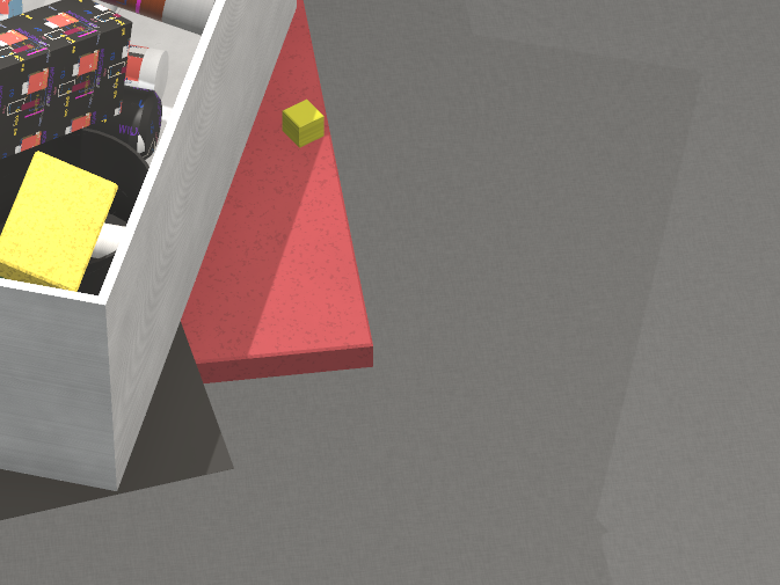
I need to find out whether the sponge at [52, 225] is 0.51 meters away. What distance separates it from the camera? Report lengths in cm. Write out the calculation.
True size ~ 7.3 cm
Edge pixels: (11, 212), (94, 246)
Size in the image = sqrt((94 - 11)**2 + (246 - 212)**2) = 90 px
Focal length ~ 3370 px
Distance = focal length * true size / size in the image = 3370 * 7.3 / 90 = 273.3 cm
